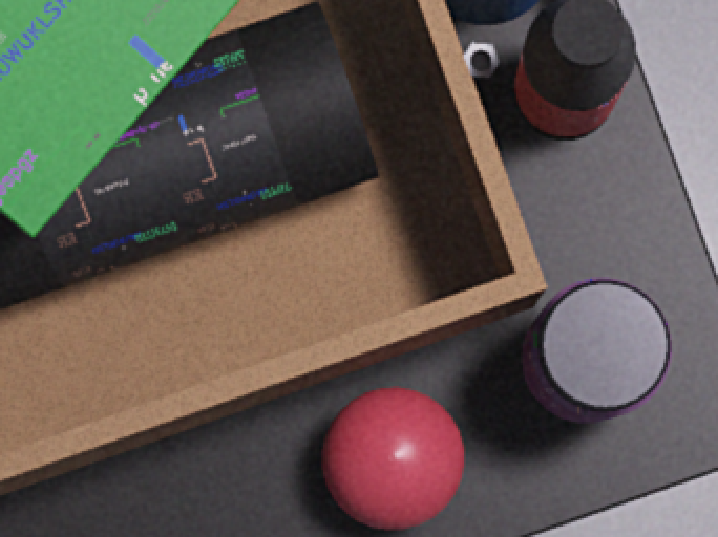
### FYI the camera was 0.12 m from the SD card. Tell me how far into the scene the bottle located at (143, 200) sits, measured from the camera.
I'd estimate 1.064 m.

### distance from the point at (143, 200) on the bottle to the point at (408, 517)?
The distance is about 0.189 m.

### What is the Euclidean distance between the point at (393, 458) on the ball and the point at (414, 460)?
Around 0.01 m.

